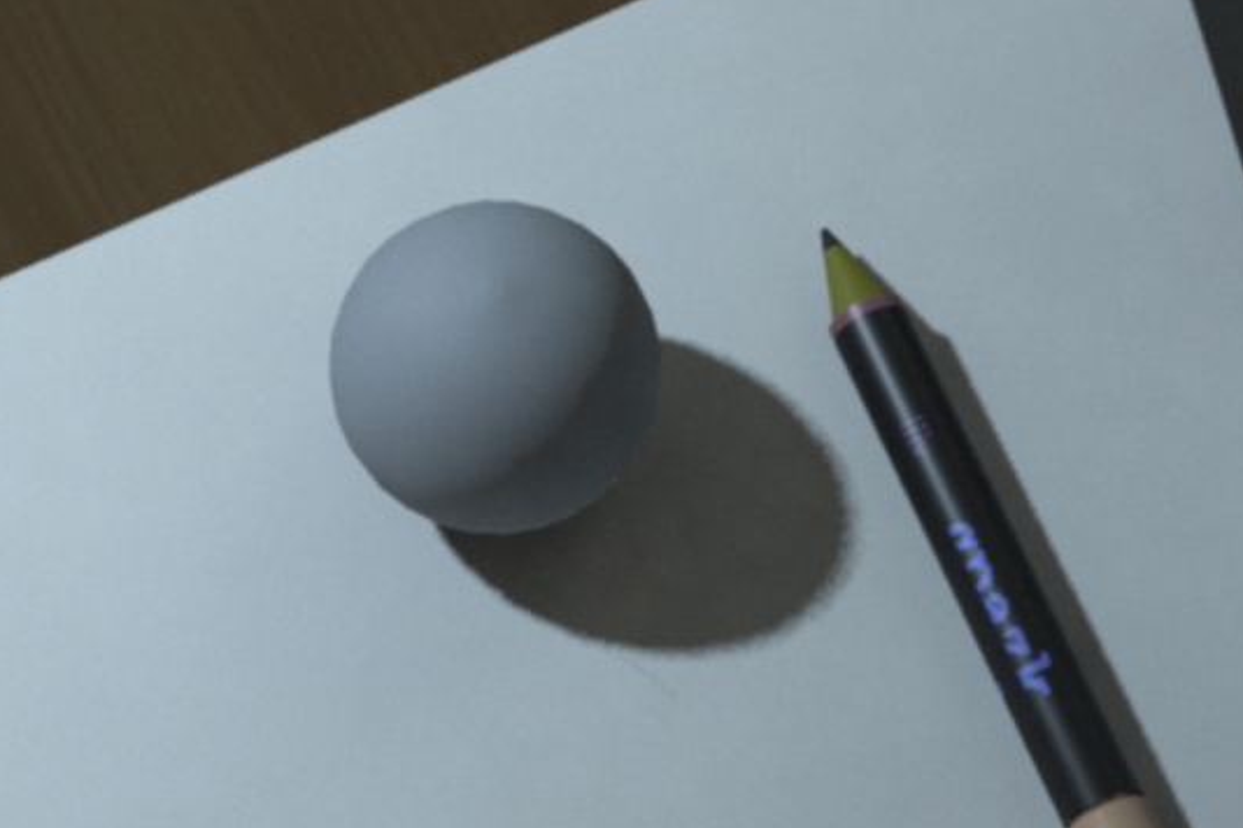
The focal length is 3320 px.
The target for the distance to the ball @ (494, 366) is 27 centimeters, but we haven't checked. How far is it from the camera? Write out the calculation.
True size ≈ 3.9 cm
Edges: (329, 366), (659, 366)
Size in pixels = 659 - 329 = 330 px
Depth = focal length × true size / size in pixels = 3320 × 3.9 / 330 = 39.2 cm
